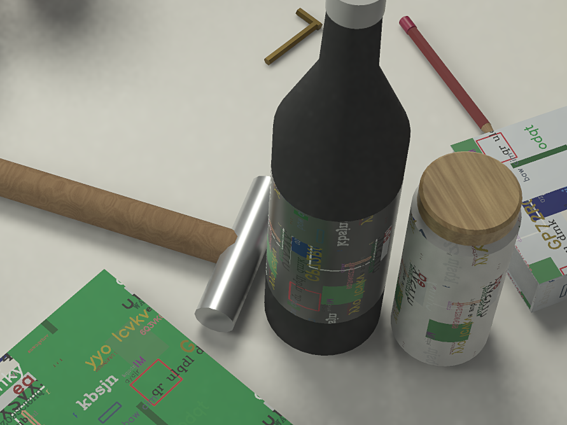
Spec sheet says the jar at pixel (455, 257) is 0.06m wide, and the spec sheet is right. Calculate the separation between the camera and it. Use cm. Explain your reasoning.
Actual size = 6.0 cm (from the question)
Opposite edges: (402, 249), (508, 268)
Apparent size = √((508 - 402)² + (268 - 249)²) = 108 px
Focal length ≈ 1470 px
Depth = focal length · actual size / apparent size = 1470 · 6.0 / 108 = 81.7 cm
